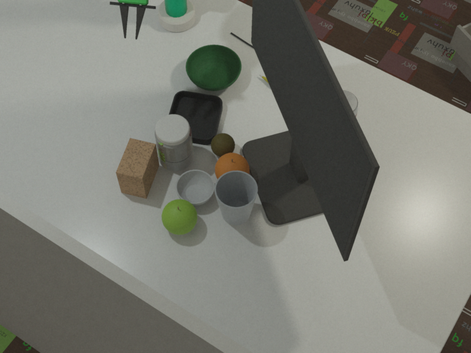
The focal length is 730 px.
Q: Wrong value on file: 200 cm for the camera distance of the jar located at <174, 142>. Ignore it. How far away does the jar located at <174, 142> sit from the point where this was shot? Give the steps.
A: True size: about 7.6 cm
Endpoints: (156, 144), (191, 140)
Size in the image = sqrt((191 - 156)^2 + (144 - 140)^2) = 35 px
Distance from the camera = focal length * true size / size in the image = 730 * 7.6 / 35 = 158.5 cm
